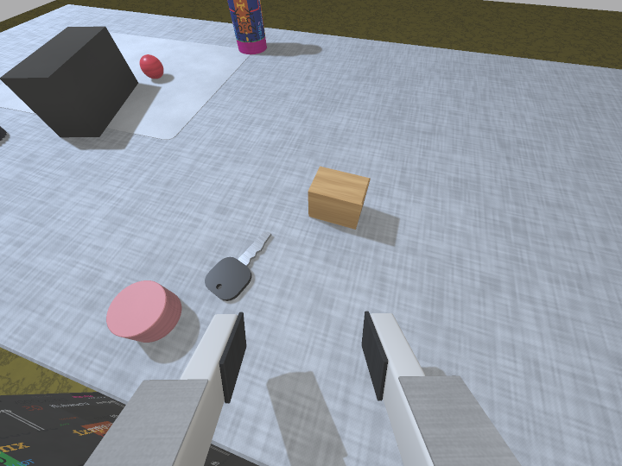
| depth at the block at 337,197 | 17 centimeters |
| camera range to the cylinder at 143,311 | 14.1 centimeters |
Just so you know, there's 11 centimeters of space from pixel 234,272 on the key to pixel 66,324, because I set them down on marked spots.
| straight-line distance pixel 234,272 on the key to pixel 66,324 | 11 centimeters |
